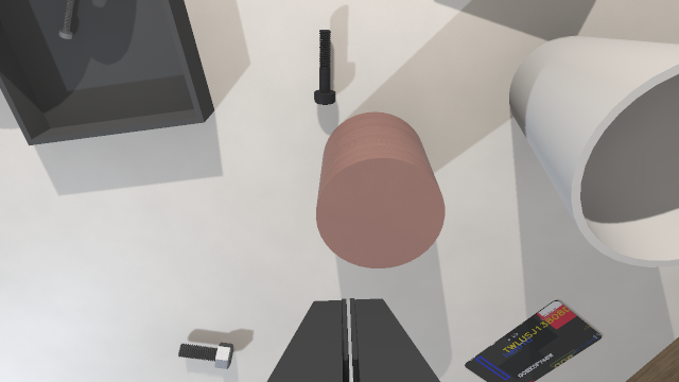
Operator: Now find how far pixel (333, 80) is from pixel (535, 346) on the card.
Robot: 24.3 cm
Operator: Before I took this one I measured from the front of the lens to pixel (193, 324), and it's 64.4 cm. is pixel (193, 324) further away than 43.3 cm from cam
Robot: yes
